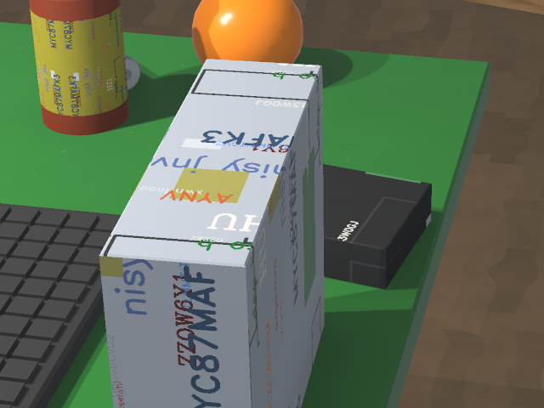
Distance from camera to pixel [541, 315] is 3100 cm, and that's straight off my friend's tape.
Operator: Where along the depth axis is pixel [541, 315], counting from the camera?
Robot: It looks closer to 236.9 cm, so I'd double-check that 3100 cm.
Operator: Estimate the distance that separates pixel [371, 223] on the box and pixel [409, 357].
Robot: 8.5 cm
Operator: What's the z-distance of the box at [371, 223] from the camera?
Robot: 87.8 cm
